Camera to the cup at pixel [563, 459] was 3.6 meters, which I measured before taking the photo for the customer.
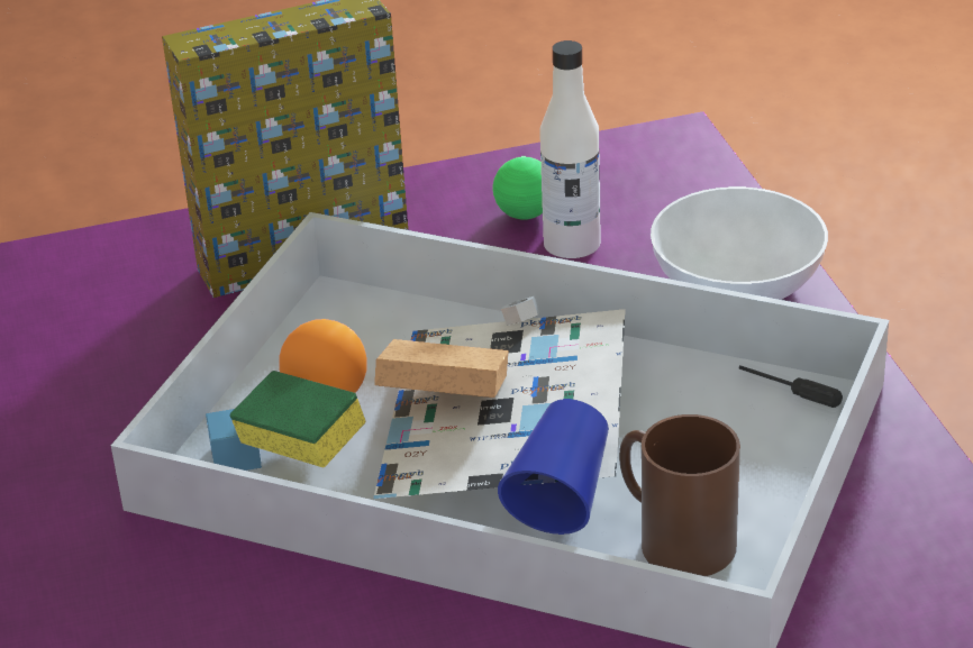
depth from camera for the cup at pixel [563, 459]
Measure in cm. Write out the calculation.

Distance ~ 360.0 cm (given)
There's nothing to calculate: the depth is 360.0 cm.
